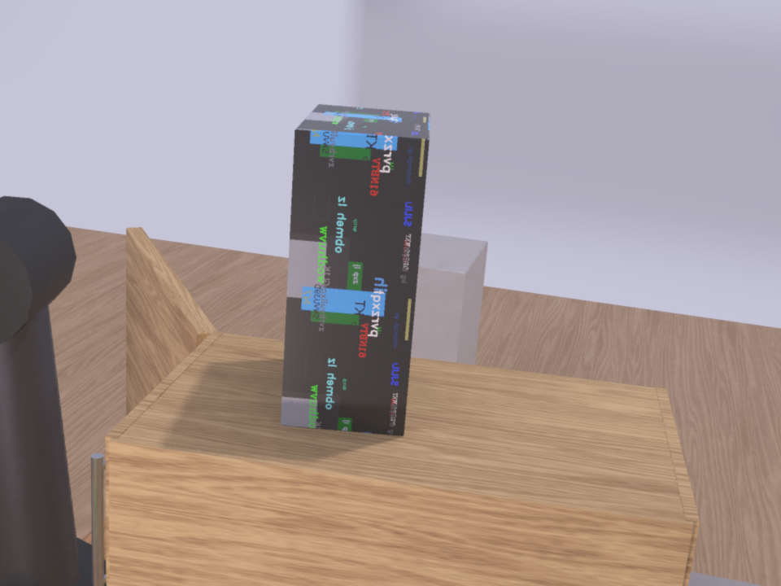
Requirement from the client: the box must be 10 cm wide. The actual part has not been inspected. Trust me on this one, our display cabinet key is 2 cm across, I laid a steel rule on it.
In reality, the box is 6 cm wide.
